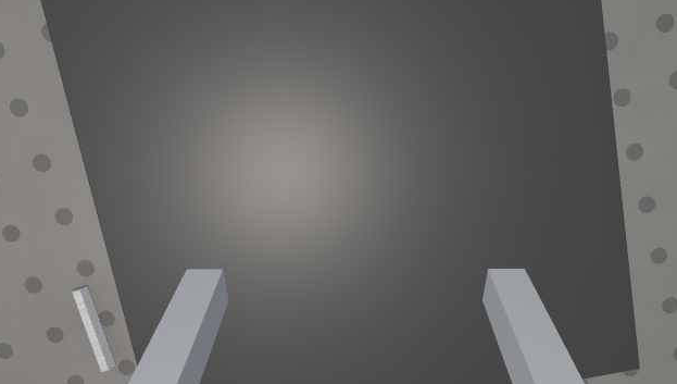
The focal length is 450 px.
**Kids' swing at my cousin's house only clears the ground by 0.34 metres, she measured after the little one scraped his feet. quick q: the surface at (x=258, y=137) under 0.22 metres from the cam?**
yes

